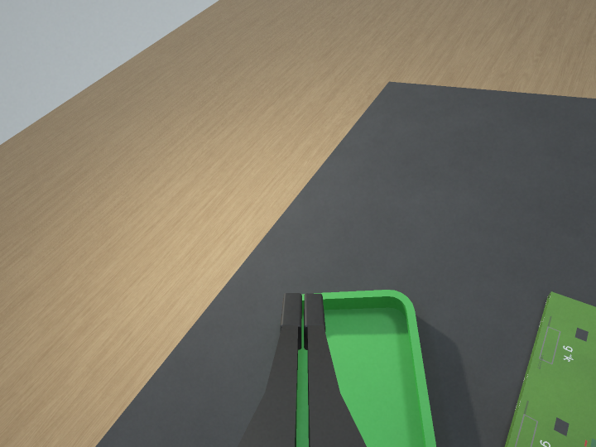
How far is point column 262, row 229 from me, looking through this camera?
1.74 metres.
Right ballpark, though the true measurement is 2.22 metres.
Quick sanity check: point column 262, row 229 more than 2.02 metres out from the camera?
Yes.
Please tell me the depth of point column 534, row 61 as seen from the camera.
2.64 metres.
